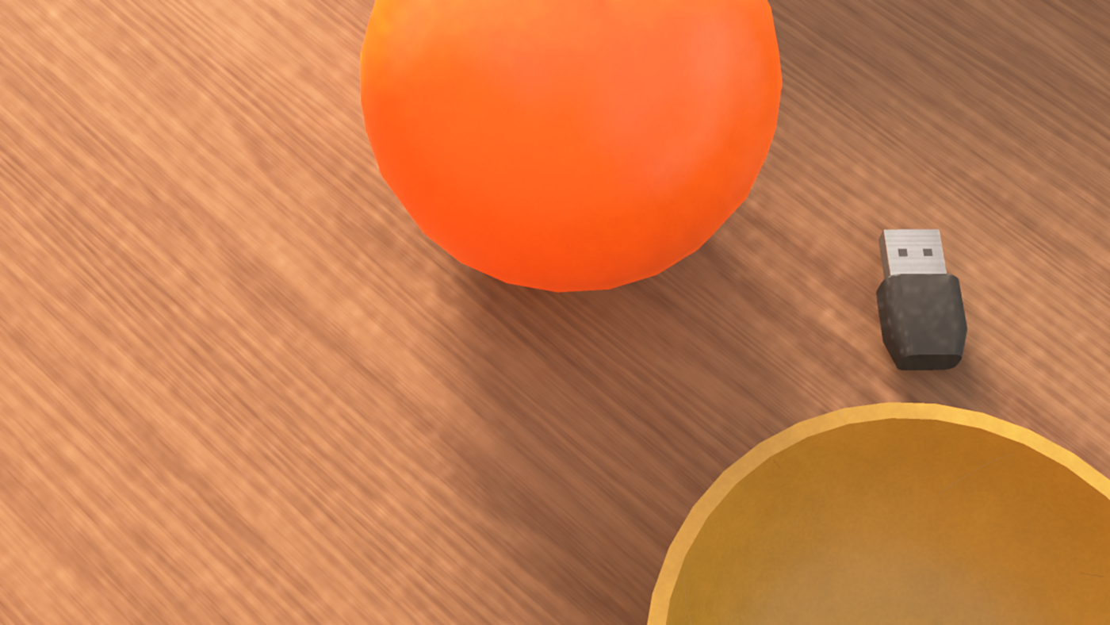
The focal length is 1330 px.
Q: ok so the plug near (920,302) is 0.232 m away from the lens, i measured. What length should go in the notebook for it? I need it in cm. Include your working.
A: Distance ≈ 23.2 cm (given)
Edge pixels: (909, 229), (930, 369)
Apparent span = √((930 - 909)² + (369 - 229)²) = 142 px
Actual span = distance × apparent span / focal length = 23.2 × 142 / 1330 = 2.5 cm
